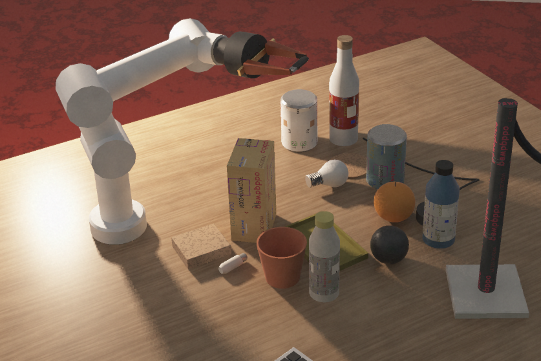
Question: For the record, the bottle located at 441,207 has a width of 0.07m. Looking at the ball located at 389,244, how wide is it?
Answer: 0.08m

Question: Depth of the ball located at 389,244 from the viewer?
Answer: 2.03m

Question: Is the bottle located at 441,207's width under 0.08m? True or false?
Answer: True

